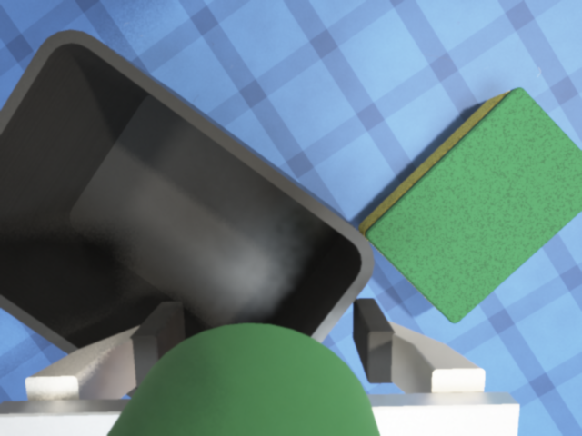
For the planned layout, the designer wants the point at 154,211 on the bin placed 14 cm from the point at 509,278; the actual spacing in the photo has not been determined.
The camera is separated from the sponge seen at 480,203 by 18 cm.
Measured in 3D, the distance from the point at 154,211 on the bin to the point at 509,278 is 20.5 cm.
